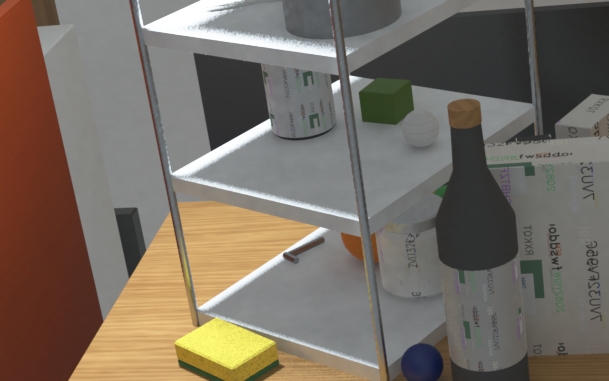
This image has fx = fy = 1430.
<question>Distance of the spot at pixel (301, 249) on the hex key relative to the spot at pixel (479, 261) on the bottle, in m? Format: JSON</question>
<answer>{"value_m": 0.41}</answer>
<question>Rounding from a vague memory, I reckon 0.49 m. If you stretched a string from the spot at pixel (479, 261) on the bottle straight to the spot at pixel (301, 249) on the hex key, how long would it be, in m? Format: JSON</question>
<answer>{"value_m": 0.41}</answer>
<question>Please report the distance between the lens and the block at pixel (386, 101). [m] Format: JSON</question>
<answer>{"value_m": 1.58}</answer>
